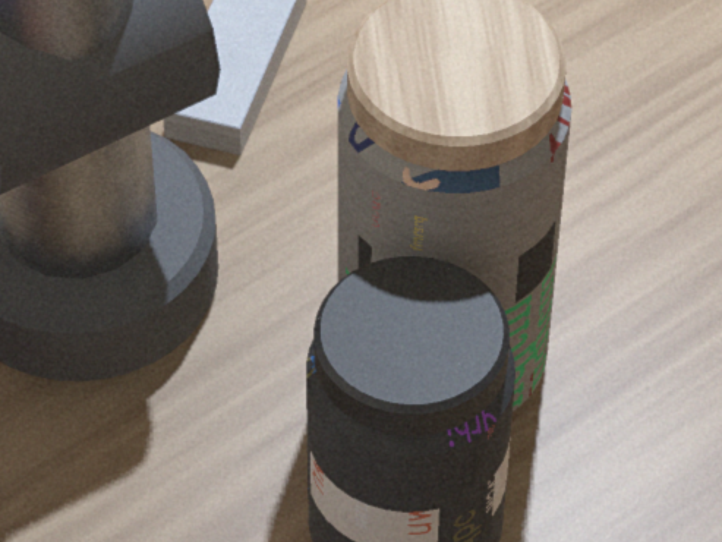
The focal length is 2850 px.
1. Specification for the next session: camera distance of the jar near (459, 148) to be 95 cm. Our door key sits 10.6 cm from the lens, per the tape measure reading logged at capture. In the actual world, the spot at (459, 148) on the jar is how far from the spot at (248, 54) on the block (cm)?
21.3 cm
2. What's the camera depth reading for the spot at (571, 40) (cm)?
104.6 cm
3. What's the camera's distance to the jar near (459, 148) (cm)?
82.3 cm
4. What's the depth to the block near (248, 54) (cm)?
102 cm
